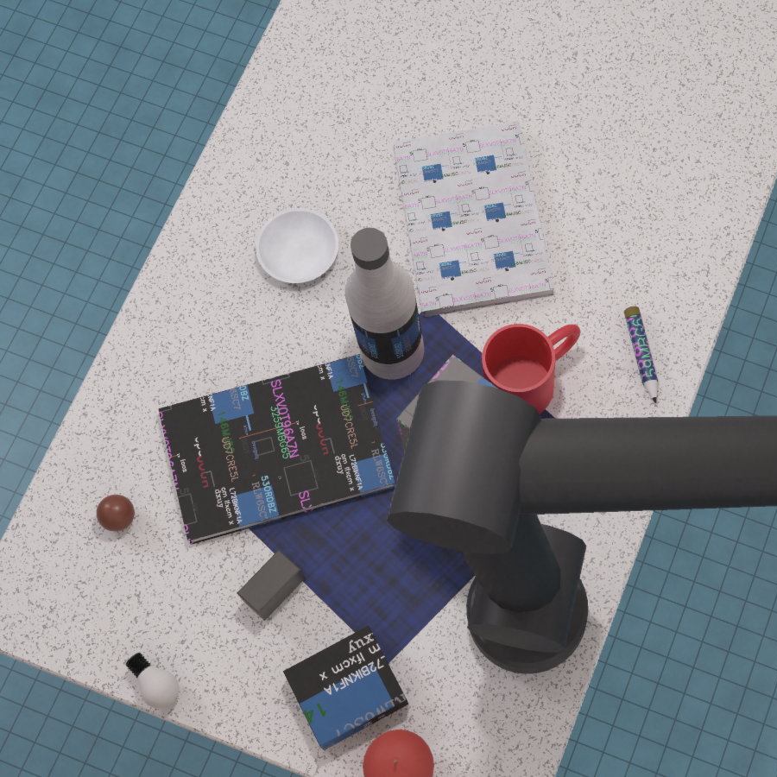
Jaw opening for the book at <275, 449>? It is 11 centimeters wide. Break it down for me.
Actual size = 11.0 cm (from the question)
So the width is 11.0 cm.
